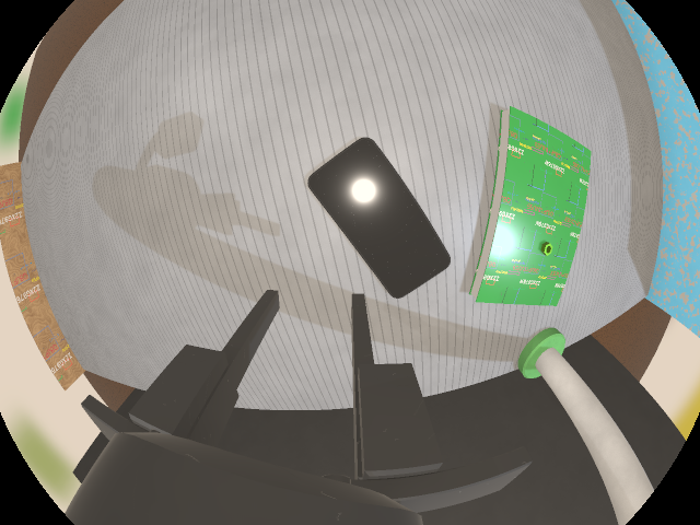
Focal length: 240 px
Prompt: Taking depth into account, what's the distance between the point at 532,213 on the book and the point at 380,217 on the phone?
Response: Approx. 163 mm

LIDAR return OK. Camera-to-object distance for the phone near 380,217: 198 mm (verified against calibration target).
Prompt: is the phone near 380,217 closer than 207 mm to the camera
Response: Yes

